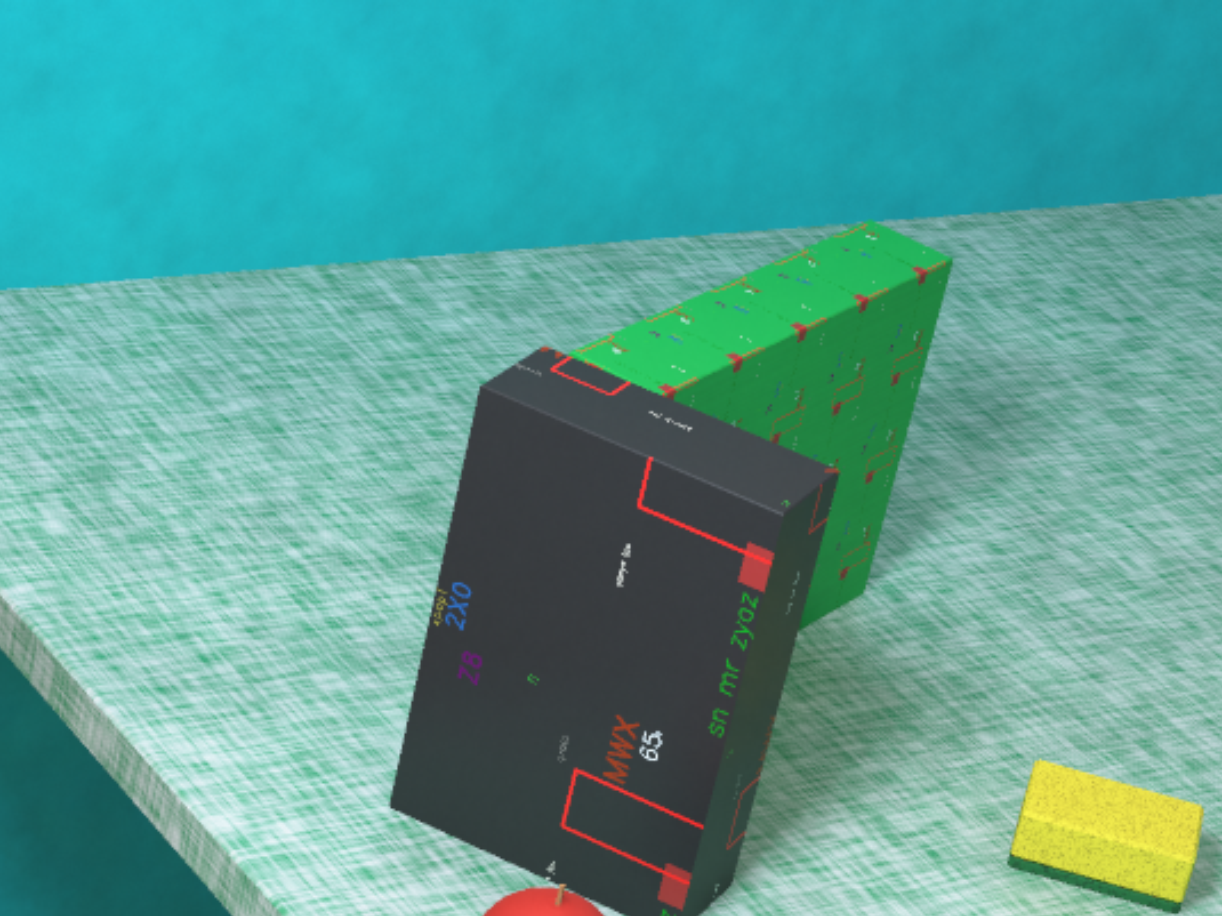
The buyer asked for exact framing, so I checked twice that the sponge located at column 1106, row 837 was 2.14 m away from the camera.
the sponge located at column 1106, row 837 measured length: 0.09 m.
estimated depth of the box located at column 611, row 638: 1.98 m.
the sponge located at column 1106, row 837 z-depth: 2.14 m.
